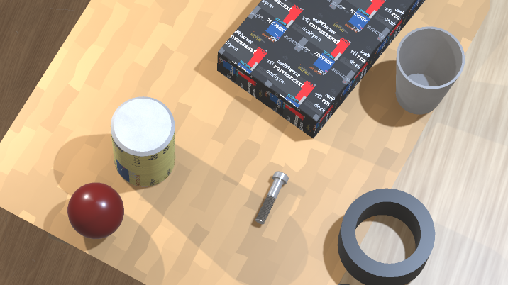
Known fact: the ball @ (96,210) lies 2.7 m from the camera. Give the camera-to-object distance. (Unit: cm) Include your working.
Distance from the camera = 270.0 cm, as given
Answer: 270.0 cm
